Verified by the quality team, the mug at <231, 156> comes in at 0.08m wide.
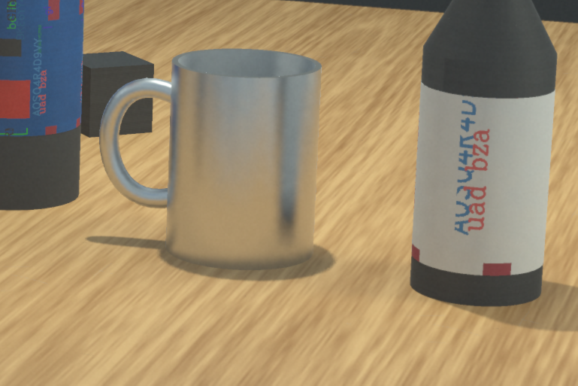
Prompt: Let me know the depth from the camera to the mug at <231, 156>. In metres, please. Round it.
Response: 0.82m

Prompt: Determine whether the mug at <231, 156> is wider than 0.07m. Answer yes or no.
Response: yes

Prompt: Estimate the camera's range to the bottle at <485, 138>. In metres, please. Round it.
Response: 0.78m

